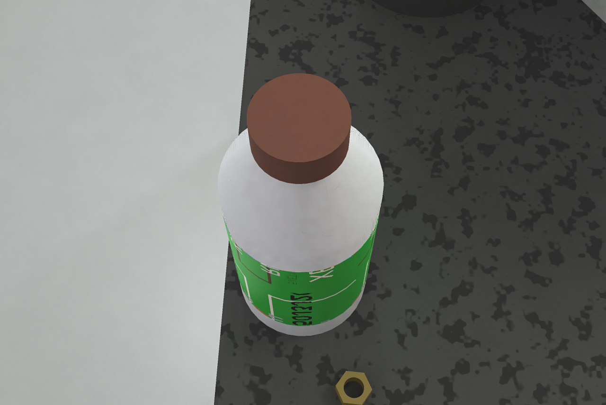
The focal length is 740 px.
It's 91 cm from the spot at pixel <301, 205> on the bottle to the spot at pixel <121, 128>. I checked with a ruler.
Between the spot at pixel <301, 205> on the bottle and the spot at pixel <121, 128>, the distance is 91 cm.
